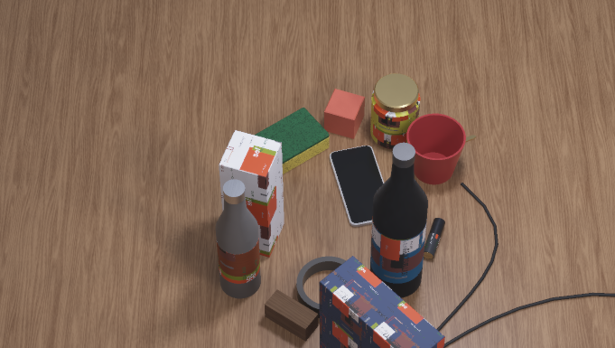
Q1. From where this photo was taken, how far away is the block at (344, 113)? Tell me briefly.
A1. It's roughly 2.54 m from the lens.

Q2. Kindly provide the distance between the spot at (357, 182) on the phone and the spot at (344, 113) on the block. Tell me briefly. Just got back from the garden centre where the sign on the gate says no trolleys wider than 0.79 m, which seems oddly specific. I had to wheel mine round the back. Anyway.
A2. Roughly 0.11 m in a straight line.

